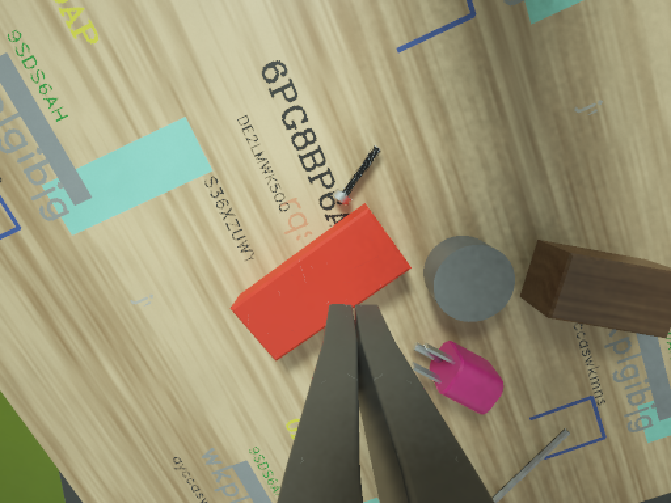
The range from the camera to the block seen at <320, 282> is 18.5 centimeters.
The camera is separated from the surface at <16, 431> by 121.3 centimeters.
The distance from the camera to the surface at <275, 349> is 19.3 centimeters.
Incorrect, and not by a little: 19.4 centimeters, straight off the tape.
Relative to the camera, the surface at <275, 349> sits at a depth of 19.4 centimeters.
